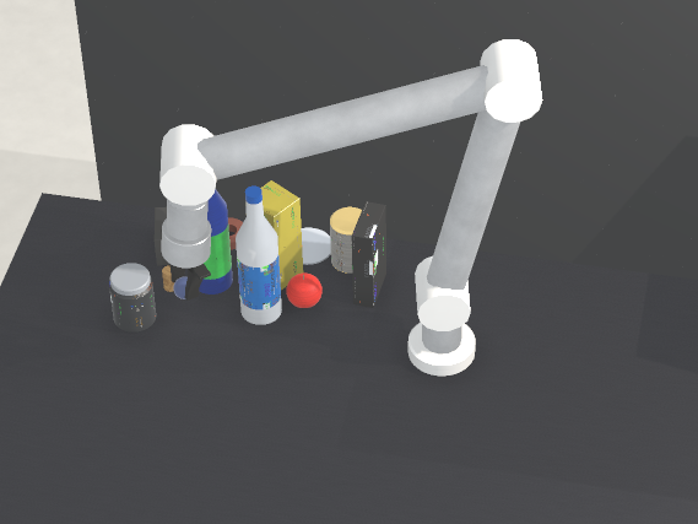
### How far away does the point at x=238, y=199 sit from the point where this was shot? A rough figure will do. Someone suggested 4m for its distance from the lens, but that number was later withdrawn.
approximately 4.7m

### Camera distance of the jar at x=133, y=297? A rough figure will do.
approximately 4m

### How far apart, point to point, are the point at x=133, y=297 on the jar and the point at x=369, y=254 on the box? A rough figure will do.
approximately 0.4m

